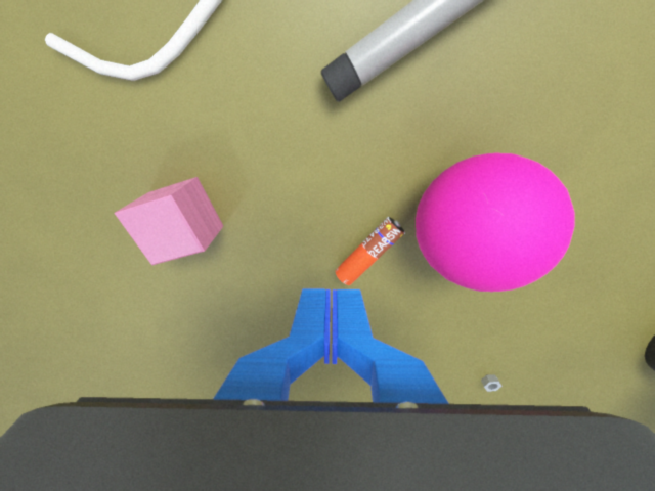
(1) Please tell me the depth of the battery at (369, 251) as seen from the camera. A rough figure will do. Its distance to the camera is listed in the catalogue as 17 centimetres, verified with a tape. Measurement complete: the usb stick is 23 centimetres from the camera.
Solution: 17 centimetres
